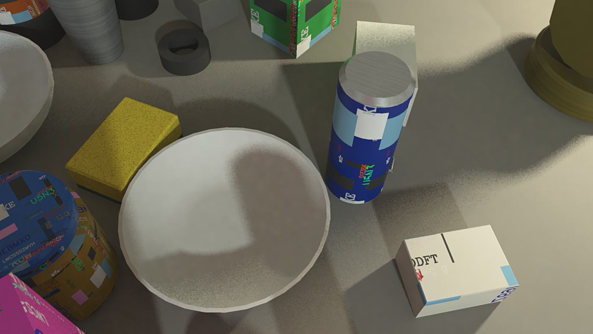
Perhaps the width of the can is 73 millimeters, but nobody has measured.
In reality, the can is 51 millimeters wide.
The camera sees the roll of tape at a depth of 520 millimeters.
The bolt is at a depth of 438 millimeters.
